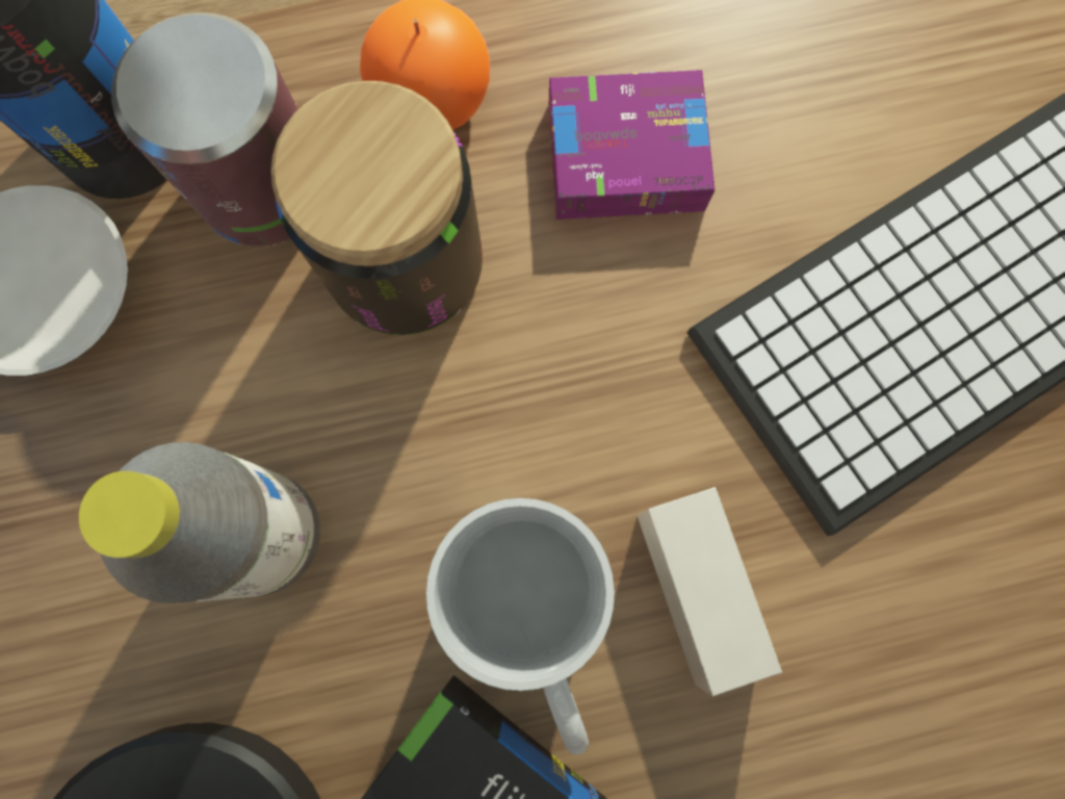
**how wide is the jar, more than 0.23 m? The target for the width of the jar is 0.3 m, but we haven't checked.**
no

